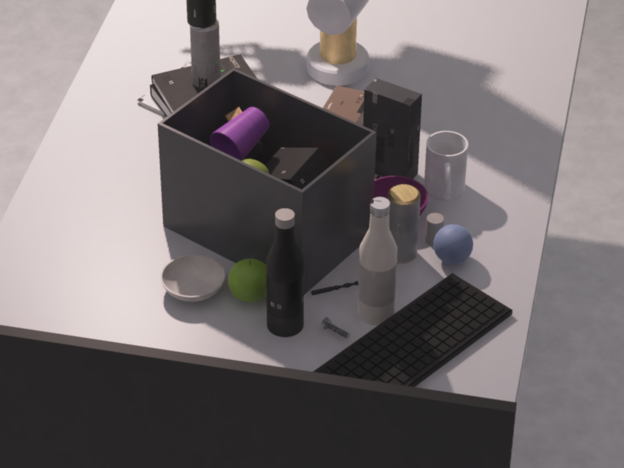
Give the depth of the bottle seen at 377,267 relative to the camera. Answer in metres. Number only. 3.07
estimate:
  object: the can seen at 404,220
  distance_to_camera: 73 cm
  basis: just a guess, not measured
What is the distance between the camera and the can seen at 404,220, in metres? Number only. 3.2
